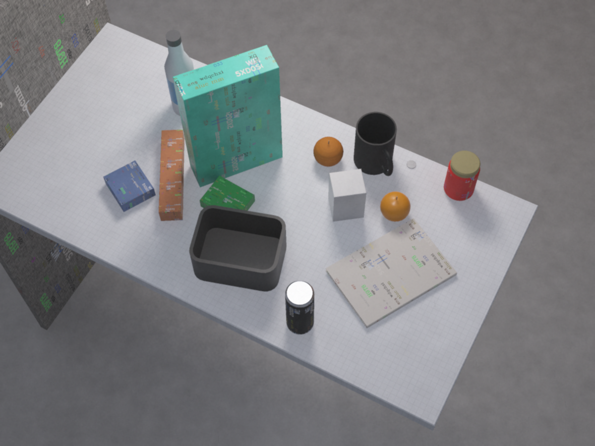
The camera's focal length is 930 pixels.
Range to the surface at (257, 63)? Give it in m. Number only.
1.72

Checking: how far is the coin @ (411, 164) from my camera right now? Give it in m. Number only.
1.96

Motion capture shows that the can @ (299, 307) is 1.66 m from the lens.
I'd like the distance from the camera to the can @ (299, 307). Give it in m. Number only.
1.66

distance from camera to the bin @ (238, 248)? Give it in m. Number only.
1.86

